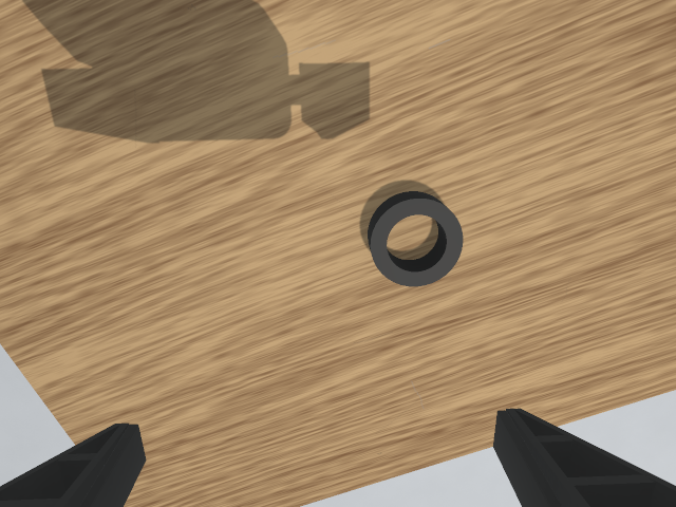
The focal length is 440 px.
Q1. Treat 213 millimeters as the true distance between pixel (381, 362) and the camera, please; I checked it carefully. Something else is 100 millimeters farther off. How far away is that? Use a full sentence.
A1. That would be 313 millimeters.

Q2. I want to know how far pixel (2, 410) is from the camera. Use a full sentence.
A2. Pixel (2, 410) has a depth from the camera of 218 millimeters.

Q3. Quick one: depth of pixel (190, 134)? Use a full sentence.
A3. In camera coordinates, pixel (190, 134) has a depth of 176 millimeters.

